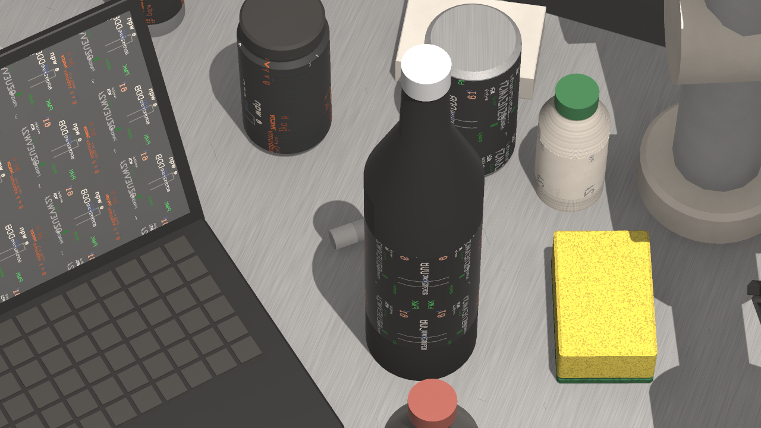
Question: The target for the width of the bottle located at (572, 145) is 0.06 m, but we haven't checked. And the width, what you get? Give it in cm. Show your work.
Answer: Depth ≈ 190.4 cm
Endpoints: (537, 139), (608, 146)
Span in pixels = √((608 − 537)² + (146 − 139)²) = 71 px
Focal length ≈ 2780 px
Real span = depth × span in pixels / focal length = 190.4 × 71 / 2780 = 4.9 cm
